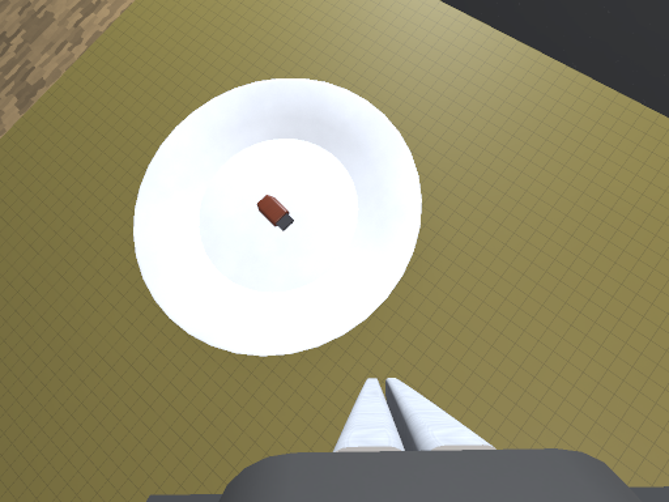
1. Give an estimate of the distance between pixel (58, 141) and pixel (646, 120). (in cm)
The distance from pixel (58, 141) to pixel (646, 120) is 56.6 cm.
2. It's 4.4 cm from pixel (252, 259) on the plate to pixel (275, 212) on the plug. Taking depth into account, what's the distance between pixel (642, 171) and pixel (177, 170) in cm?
The straight-line distance between pixel (642, 171) and pixel (177, 170) is 39 cm.
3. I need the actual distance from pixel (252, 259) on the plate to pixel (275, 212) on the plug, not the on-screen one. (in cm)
The straight-line distance between pixel (252, 259) on the plate and pixel (275, 212) on the plug is 4.4 cm.
